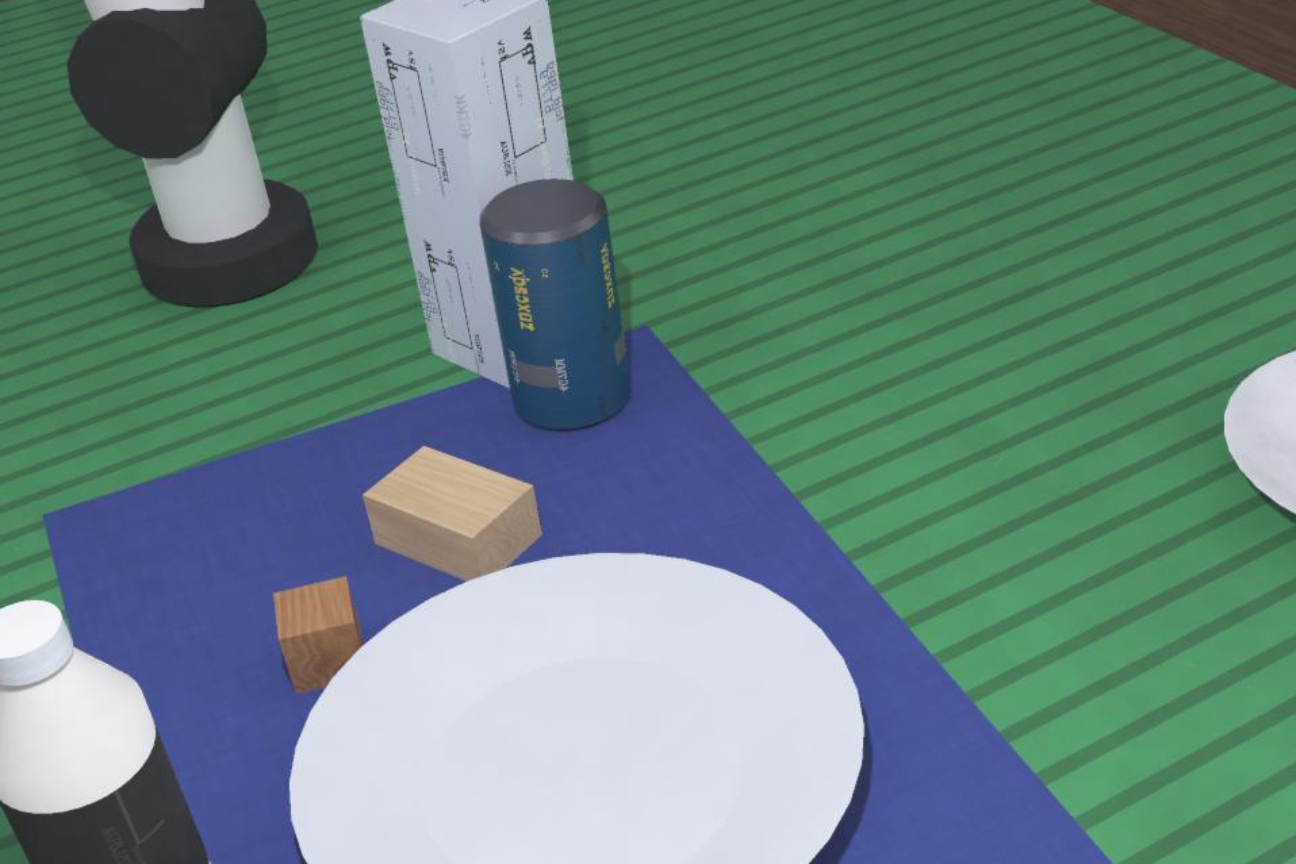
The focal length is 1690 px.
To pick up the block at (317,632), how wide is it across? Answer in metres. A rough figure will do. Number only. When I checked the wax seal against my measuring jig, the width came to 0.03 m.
0.04

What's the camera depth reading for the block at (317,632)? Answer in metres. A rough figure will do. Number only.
0.76

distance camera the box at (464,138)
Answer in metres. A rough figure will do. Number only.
0.86

